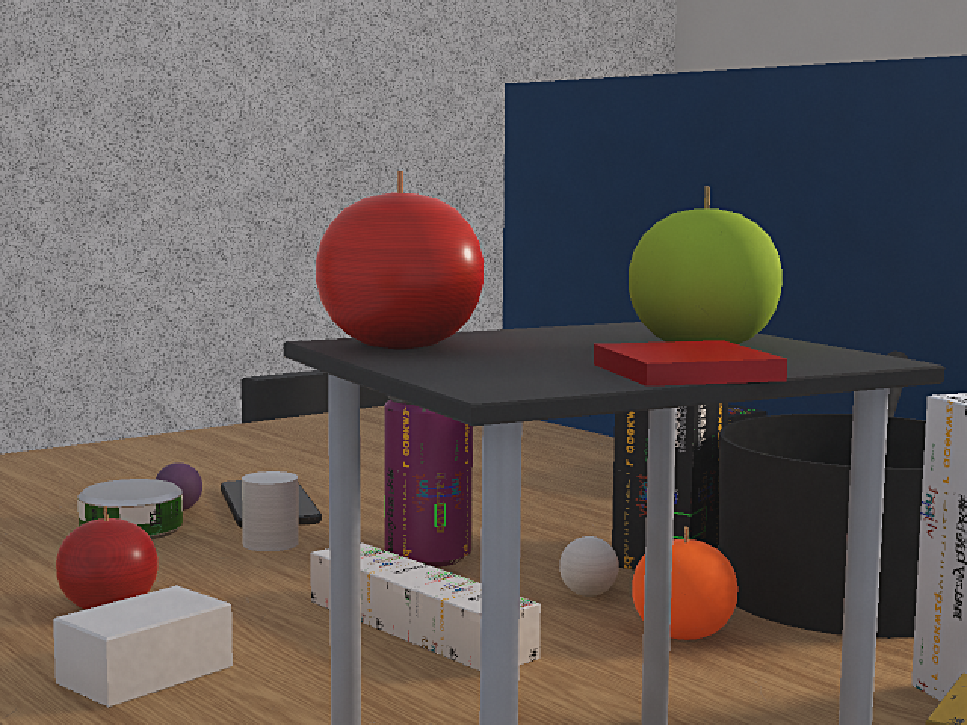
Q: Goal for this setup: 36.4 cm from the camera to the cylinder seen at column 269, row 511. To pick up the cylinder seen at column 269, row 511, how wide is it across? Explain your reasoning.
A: Distance ≈ 110.5 cm
Edge pixels: (242, 511), (296, 511)
Span in the image = 296 − 242 = 54 px
Focal length ≈ 1380 px
True span = distance × span in the image ÷ focal length = 110.5 × 54 ÷ 1380 = 4.3 cm
